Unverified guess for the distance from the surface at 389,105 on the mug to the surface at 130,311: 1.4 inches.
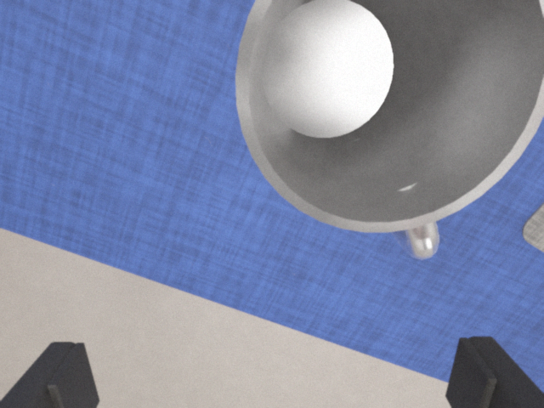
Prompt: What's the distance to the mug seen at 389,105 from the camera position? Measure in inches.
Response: 6.9 inches.

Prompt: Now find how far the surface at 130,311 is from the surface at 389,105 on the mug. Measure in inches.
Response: 44.1 inches.

